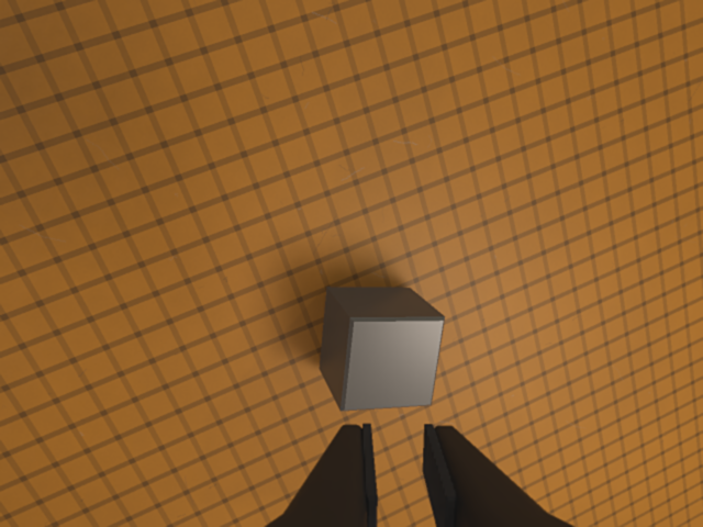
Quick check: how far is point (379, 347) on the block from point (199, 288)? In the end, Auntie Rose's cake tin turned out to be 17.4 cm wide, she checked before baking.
~6.1 cm

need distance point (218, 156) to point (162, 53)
~3.2 cm

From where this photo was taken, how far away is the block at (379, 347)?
~16.2 cm

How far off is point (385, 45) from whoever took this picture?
~16.8 cm

